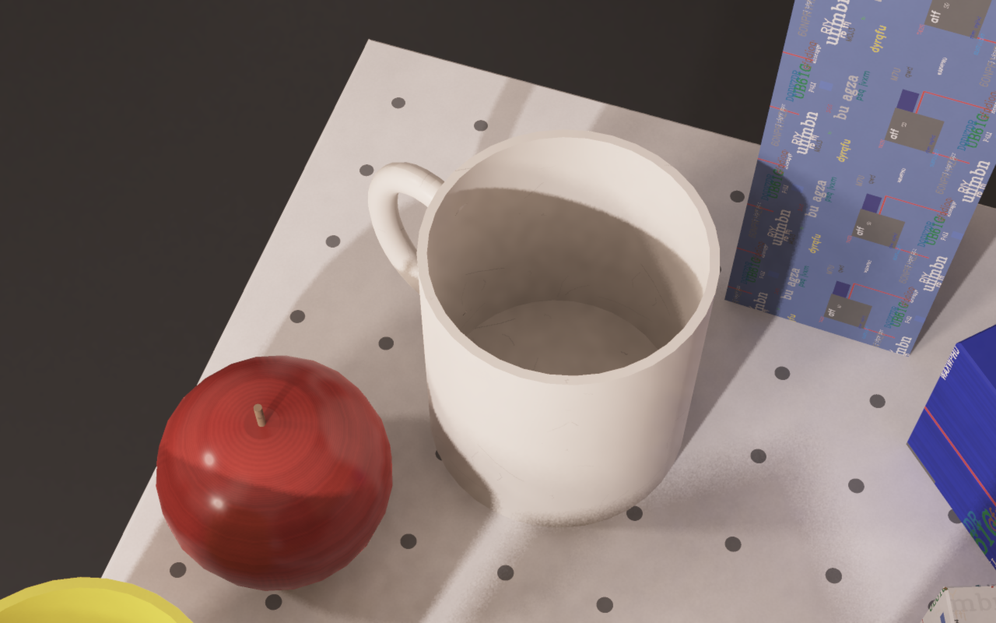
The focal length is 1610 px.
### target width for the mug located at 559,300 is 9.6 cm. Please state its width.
9.4 cm

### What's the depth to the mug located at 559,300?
58.4 cm

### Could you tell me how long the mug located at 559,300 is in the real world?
13.3 cm

